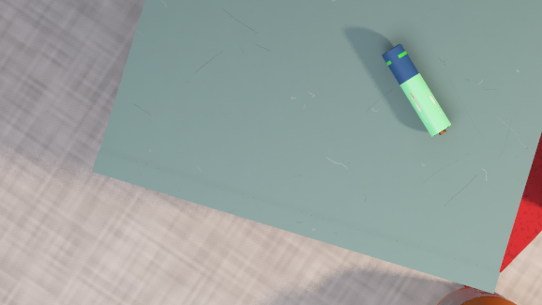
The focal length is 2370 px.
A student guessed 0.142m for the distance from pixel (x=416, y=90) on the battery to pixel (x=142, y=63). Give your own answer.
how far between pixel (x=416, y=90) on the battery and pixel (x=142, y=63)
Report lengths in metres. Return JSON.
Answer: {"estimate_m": 0.127}
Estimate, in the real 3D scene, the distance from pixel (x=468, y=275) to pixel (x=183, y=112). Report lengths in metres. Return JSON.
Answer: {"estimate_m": 0.151}
